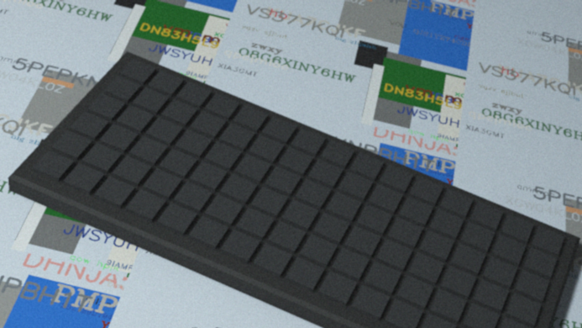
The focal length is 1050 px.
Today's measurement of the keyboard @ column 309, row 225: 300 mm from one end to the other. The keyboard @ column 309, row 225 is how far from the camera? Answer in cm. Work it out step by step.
Real span ≈ 30.0 cm (from the question)
Opposite edges: (67, 114), (551, 326)
Apparent span = √((551 - 67)² + (326 - 114)²) = 528 px
Depth = focal length × real span / apparent span = 1050 × 30.0 / 528 = 59.7 cm
